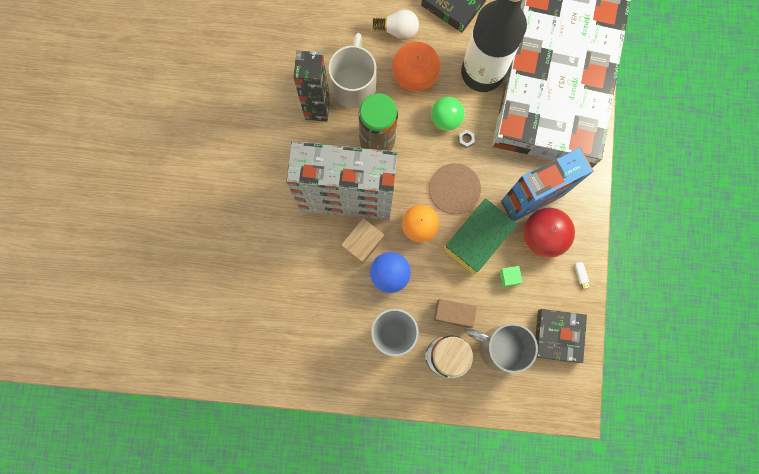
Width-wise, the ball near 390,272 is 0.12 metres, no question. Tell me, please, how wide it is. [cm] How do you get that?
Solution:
True size ≈ 12.0 cm (from the question)
There's nothing to calculate: the width is 12.0 cm.
